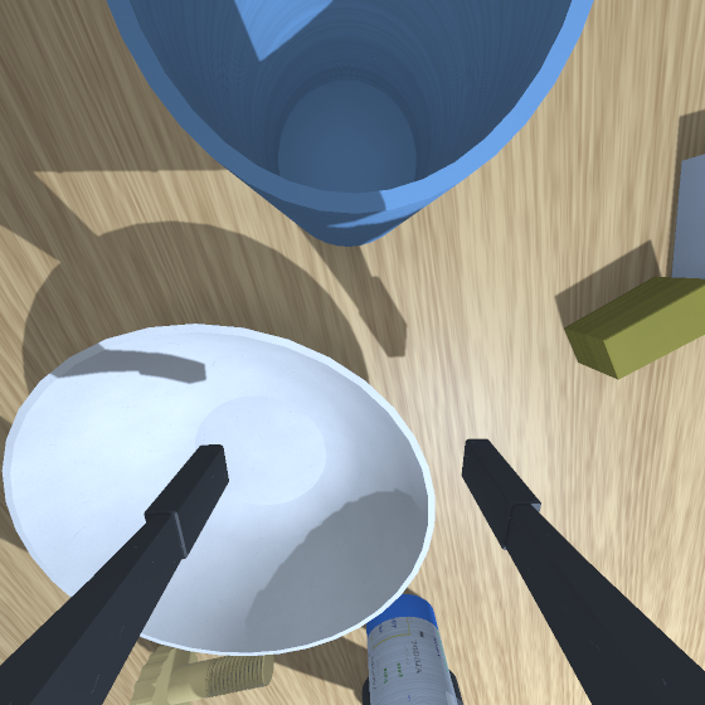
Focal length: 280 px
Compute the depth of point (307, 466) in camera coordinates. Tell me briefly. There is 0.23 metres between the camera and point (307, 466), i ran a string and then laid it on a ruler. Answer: No need to estimate: it's 0.23 metres.
